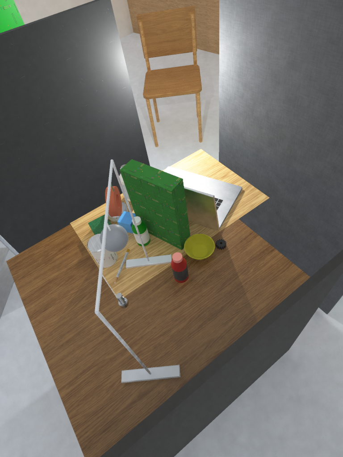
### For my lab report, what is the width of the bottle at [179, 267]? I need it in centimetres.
4.6 cm

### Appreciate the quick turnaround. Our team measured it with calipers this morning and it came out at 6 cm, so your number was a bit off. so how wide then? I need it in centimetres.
6 cm

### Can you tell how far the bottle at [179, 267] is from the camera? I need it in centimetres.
112.7 cm

